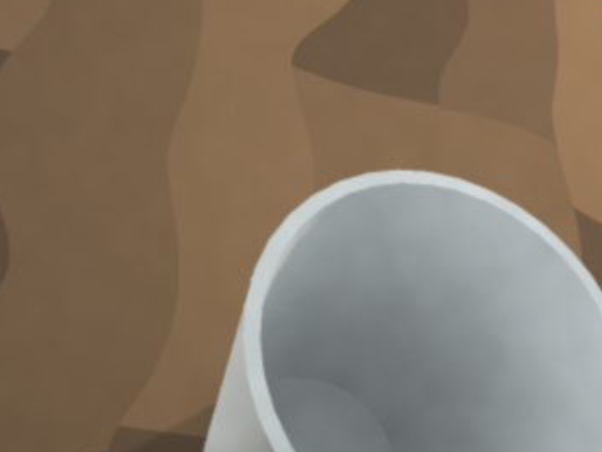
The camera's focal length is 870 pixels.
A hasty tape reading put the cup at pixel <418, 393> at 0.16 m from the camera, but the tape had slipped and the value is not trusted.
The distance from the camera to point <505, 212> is 0.182 m.
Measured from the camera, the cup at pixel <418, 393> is 0.227 m away.
